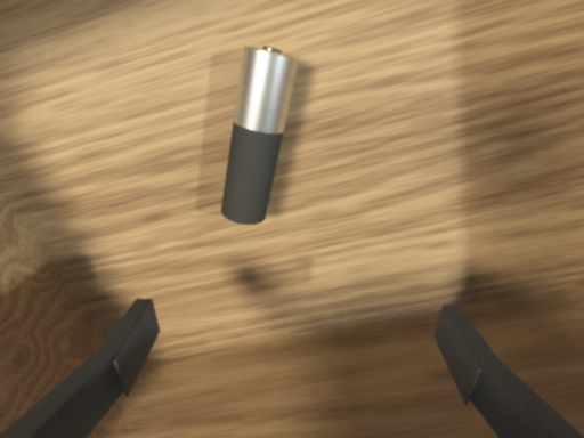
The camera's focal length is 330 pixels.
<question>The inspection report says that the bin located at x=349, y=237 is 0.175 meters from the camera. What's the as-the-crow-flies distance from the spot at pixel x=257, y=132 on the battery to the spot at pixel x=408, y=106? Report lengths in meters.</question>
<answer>0.067 meters.</answer>
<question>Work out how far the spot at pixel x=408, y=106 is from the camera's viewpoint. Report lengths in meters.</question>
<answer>0.144 meters.</answer>
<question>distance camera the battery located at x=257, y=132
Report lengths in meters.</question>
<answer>0.129 meters.</answer>
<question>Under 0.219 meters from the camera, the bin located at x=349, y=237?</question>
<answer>Yep.</answer>
